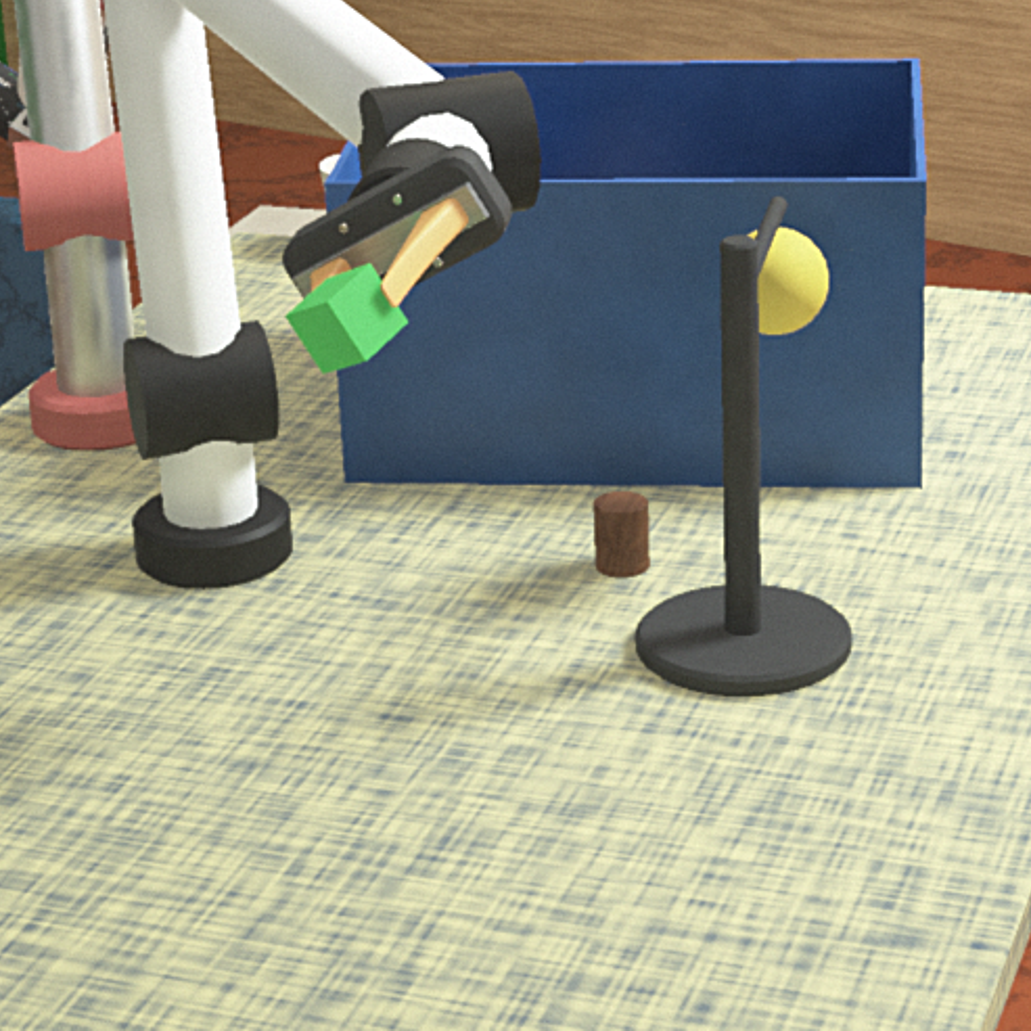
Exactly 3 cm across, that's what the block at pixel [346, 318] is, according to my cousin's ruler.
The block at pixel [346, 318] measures 3 cm across.
